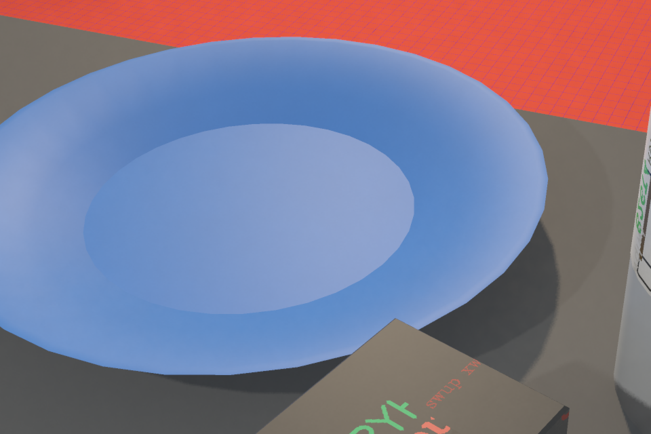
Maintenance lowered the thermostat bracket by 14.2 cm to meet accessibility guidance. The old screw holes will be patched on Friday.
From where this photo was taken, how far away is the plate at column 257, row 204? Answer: 34.3 cm
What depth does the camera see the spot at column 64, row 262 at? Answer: 31.7 cm
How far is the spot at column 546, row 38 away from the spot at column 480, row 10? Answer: 20.2 cm
